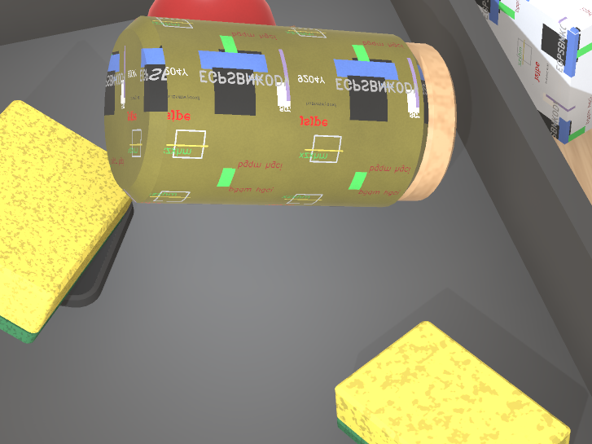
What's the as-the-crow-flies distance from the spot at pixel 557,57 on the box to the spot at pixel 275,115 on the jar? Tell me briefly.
Roughly 0.164 metres in a straight line.
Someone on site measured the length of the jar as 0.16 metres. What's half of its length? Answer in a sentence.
Going by the figure you gave, it's 0.08 metres.
